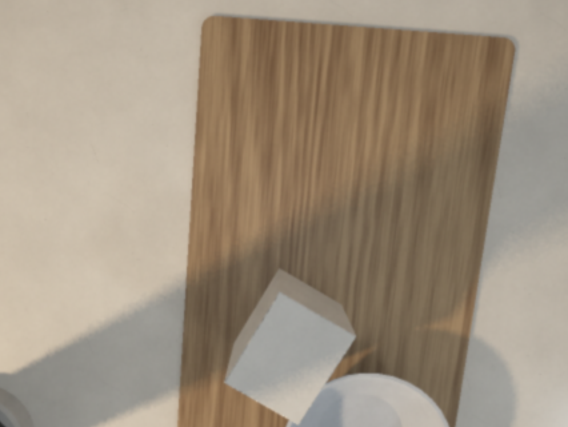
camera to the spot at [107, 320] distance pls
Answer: 448 mm
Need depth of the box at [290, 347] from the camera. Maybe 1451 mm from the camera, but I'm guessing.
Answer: 358 mm
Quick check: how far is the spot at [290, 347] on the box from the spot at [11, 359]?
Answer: 258 mm
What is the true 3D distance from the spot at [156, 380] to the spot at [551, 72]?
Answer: 396 mm
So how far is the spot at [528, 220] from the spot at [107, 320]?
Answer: 351 mm
